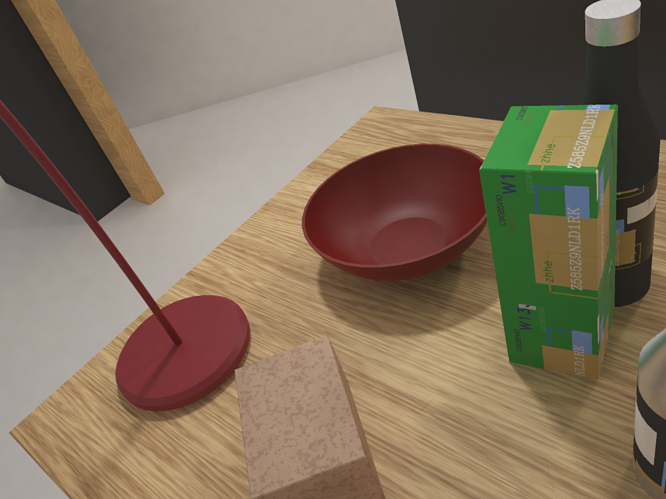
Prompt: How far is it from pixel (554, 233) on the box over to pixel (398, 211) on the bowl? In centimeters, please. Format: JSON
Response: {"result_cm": 28.9}

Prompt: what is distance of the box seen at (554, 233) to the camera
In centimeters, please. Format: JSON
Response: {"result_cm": 36.1}

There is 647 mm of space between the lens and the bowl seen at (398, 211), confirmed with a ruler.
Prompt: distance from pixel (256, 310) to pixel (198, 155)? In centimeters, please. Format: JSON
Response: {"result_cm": 195.9}

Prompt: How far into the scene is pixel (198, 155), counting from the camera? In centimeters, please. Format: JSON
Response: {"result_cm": 244.9}

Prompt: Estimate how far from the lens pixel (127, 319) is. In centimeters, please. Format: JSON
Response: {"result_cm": 176.5}

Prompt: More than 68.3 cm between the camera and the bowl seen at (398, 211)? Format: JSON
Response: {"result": false}

